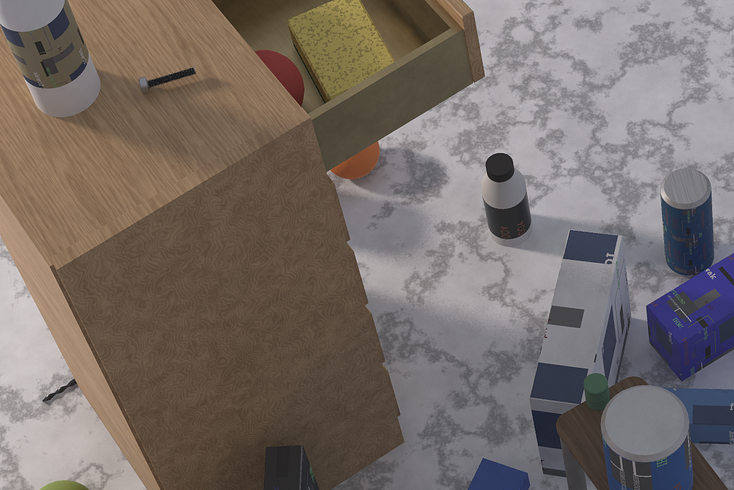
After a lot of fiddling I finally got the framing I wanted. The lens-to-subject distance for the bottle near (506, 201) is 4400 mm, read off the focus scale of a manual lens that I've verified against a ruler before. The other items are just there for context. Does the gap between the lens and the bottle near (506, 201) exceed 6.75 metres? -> No.
